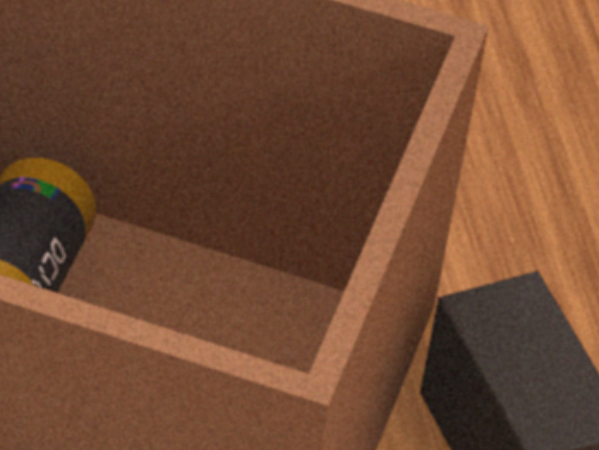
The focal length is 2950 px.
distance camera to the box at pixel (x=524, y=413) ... 1161 millimeters
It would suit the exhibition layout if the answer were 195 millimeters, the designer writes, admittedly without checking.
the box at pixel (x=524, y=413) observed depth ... 1161 millimeters
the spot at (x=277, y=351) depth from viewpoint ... 1249 millimeters
